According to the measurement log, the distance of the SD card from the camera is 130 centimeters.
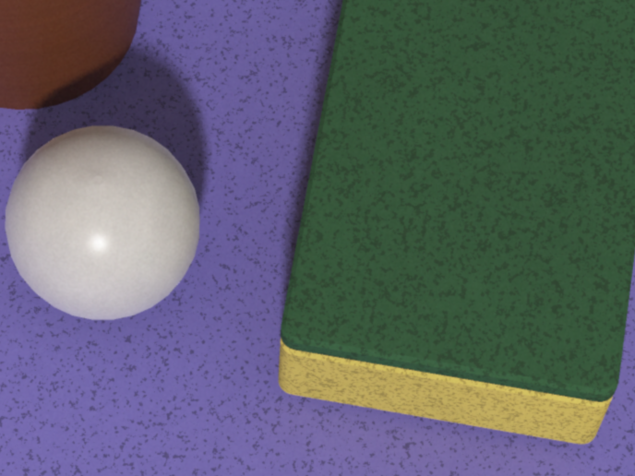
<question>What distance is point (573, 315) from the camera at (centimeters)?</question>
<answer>Approximately 48.8 centimeters.</answer>
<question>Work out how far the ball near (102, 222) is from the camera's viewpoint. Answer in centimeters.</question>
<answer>48.6 centimeters, roughly.</answer>
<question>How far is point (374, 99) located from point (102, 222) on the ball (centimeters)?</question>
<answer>It's about 6.7 centimeters.</answer>
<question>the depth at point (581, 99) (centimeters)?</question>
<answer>The depth is 51 centimeters.</answer>
